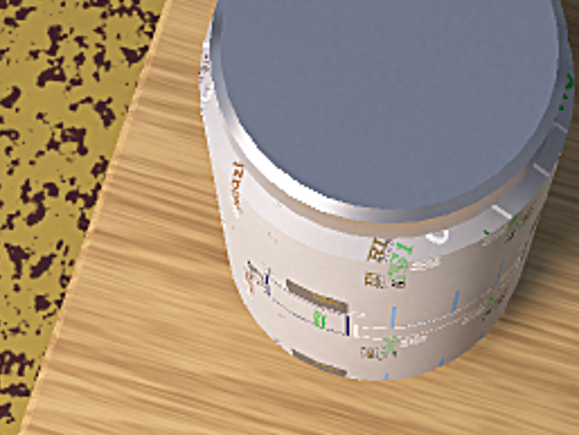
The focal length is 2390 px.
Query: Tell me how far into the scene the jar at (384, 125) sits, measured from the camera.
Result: roughly 41.7 centimeters
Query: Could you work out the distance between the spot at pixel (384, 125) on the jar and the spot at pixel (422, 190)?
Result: roughly 1.4 centimeters
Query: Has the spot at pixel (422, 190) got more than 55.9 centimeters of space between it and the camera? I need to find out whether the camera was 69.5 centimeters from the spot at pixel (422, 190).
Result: nope
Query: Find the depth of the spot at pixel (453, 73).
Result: roughly 41.9 centimeters
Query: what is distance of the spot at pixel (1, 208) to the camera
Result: roughly 150.6 centimeters
